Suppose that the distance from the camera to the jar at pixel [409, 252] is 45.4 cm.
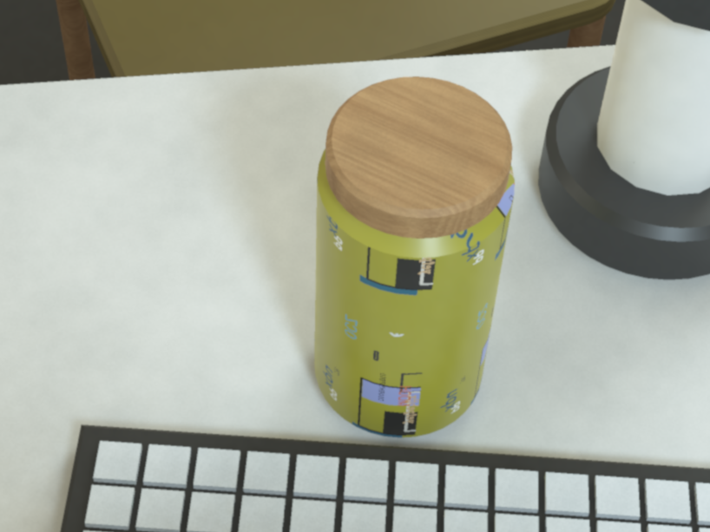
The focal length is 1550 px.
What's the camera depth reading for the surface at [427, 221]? Approximately 44.4 cm.
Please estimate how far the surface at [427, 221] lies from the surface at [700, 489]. Approximately 14.8 cm.
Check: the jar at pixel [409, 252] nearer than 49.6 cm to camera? Yes.
